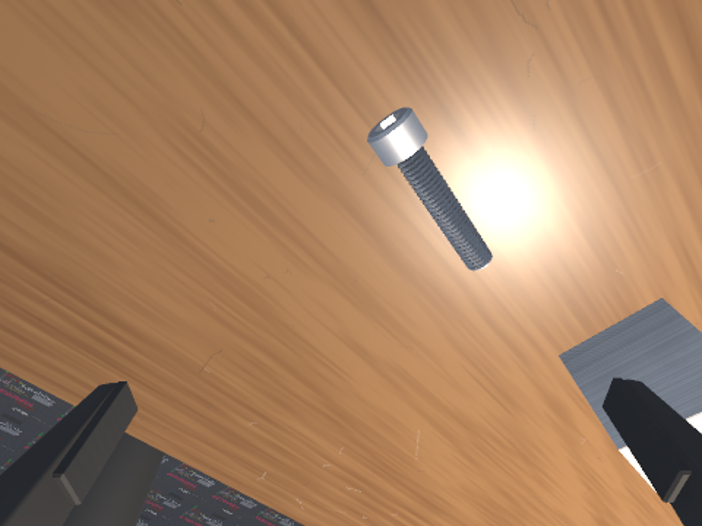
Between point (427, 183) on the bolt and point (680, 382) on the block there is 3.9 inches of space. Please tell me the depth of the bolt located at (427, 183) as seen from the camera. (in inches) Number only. 4.2
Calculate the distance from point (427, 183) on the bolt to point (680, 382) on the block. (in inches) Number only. 3.9
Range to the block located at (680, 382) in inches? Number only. 4.7
